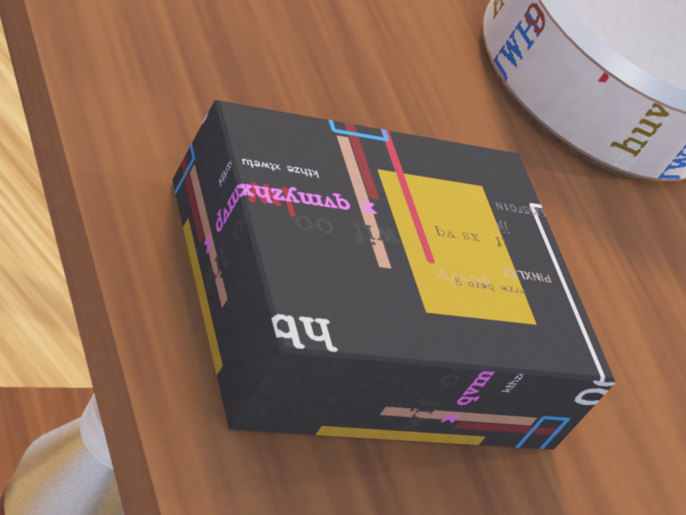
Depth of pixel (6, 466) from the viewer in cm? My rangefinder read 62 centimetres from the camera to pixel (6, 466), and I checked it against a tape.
62 centimetres from the camera.
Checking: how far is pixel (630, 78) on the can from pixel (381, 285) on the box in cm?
It comes to 13 centimetres.
